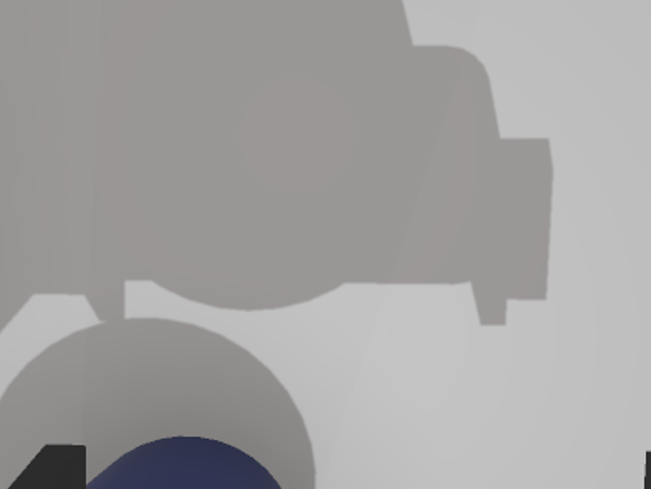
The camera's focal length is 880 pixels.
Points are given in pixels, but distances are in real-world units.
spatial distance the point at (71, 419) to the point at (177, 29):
97 millimetres
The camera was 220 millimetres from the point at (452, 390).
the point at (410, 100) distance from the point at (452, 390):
72 millimetres
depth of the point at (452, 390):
220 millimetres
